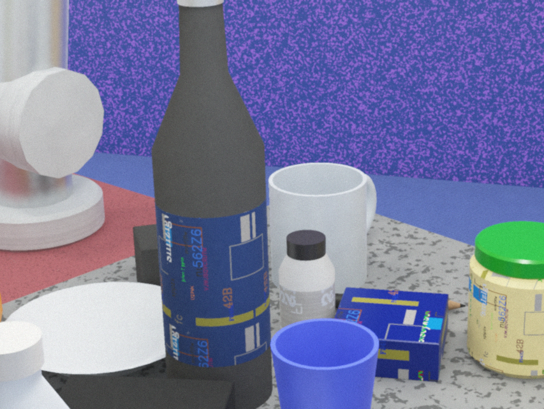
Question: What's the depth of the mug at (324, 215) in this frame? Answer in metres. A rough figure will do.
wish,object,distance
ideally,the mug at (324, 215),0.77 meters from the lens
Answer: ~0.98 meters.

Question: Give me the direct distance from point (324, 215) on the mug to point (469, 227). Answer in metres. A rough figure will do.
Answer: ~2.05 meters.

